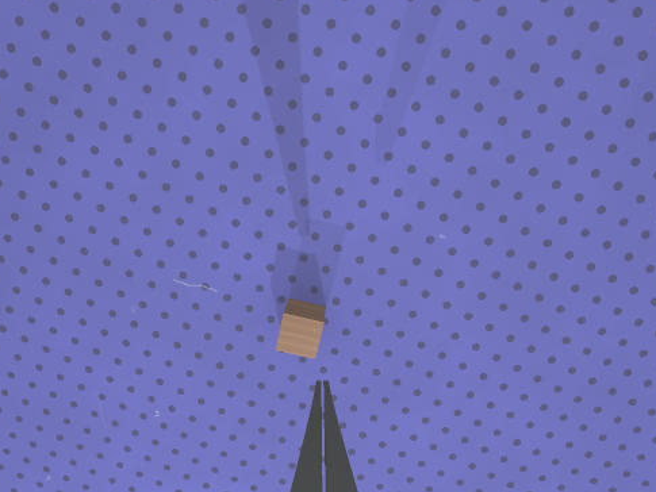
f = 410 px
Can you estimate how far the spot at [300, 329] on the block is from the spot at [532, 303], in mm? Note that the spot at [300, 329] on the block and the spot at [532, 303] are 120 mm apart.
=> I'll go with the given 120 mm.
